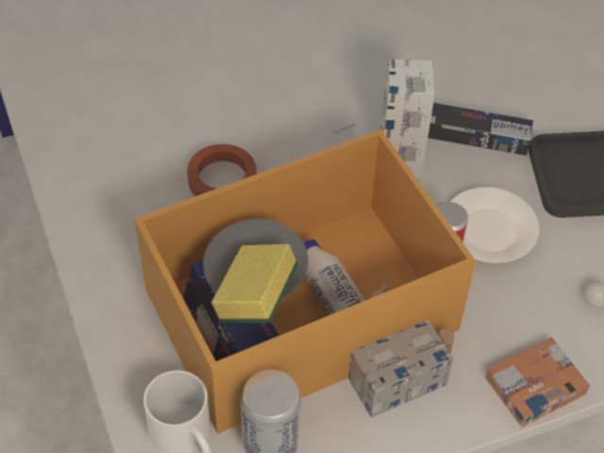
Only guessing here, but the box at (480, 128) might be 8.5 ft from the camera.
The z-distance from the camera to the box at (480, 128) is 6 ft.
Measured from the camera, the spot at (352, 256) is 5.6 ft away.
